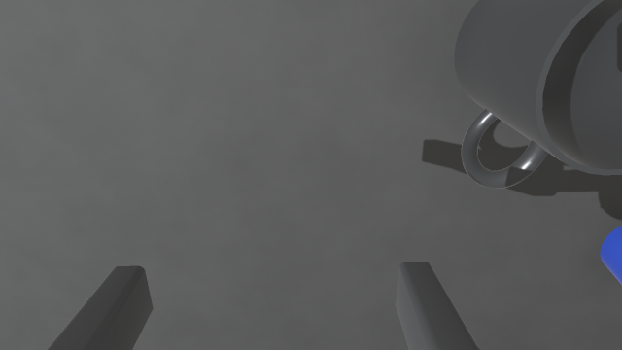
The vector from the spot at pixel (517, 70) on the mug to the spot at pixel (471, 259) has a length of 19.9 cm.
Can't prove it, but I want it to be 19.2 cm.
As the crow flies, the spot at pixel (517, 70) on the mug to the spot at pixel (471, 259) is 19.9 cm.
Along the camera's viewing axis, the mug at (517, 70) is 18.5 cm out.
